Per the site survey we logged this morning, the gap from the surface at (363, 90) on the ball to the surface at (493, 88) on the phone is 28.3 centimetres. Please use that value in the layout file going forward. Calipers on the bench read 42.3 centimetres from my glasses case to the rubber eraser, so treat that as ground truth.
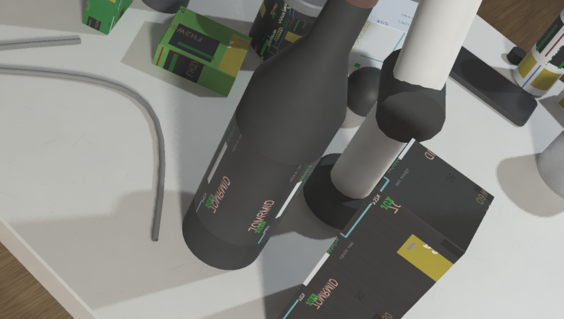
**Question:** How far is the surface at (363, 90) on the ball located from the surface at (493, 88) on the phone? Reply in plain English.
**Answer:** According to the information above, 28.3 centimetres.

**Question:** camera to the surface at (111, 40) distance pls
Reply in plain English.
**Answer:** 92.6 centimetres.

